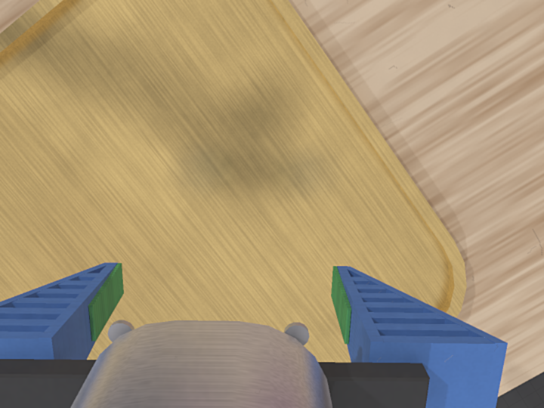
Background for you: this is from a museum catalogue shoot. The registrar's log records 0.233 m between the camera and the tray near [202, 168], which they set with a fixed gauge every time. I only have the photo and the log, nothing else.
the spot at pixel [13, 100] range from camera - 0.226 m.
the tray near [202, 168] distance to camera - 0.233 m.
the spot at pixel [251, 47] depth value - 0.222 m.
